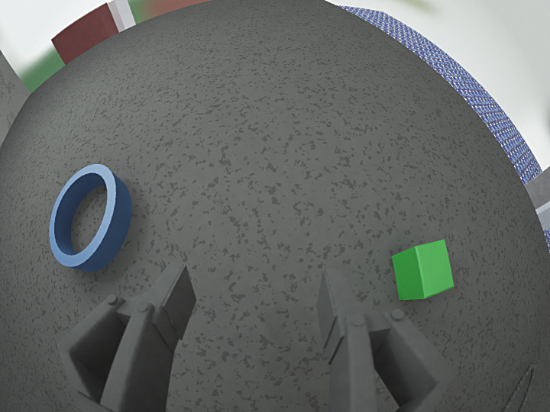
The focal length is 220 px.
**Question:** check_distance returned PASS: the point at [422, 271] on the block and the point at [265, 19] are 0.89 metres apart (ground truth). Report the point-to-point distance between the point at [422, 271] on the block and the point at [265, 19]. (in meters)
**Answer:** 0.89 metres.

